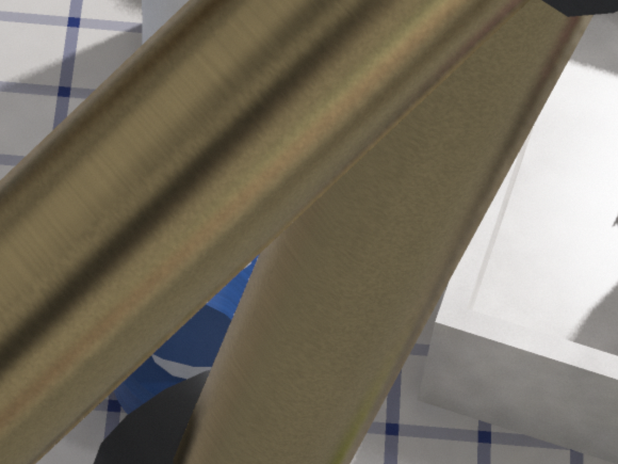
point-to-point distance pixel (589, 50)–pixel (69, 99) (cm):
26.3
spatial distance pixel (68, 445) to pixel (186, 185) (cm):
51.2
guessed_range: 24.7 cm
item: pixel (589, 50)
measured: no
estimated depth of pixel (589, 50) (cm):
115.6
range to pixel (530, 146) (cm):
112.4
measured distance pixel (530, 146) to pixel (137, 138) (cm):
60.8
